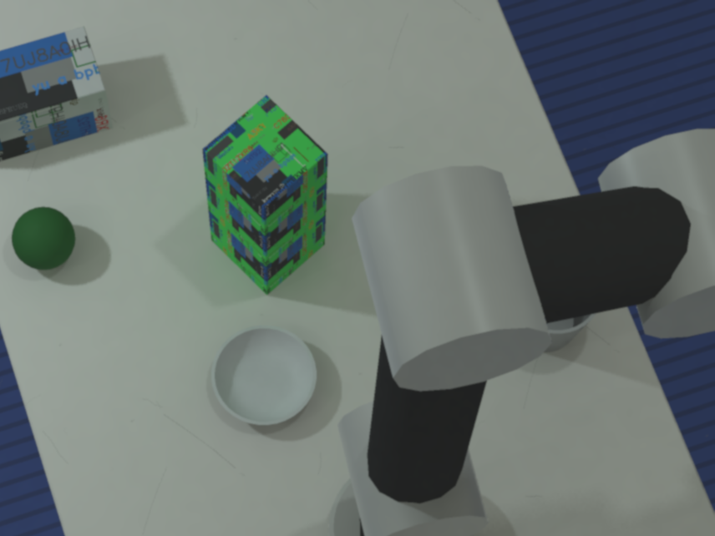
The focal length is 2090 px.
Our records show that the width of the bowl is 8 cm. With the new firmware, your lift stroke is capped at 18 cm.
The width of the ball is 5 cm.
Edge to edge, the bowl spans 8 cm.
